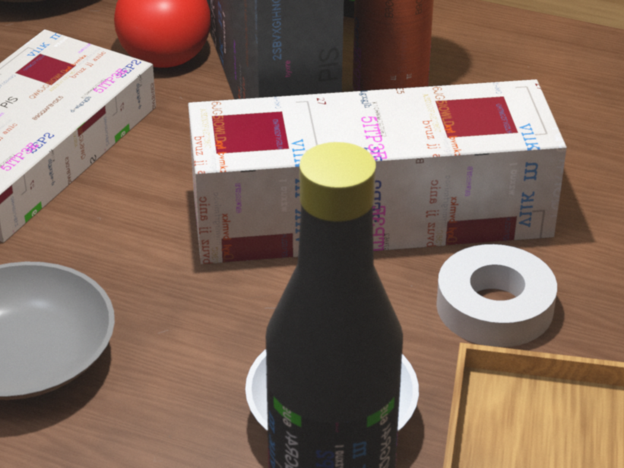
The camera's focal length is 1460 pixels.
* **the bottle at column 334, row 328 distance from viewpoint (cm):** 60
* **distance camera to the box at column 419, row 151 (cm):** 85
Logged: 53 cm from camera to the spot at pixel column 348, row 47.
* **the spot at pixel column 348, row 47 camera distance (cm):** 53
